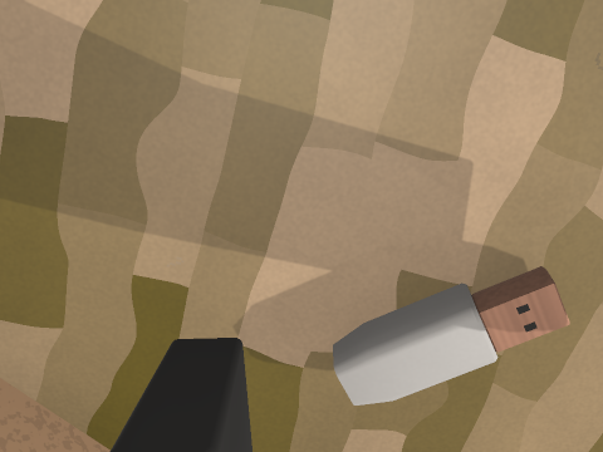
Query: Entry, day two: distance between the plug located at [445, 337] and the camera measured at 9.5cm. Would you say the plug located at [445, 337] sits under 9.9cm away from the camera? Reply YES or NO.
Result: YES
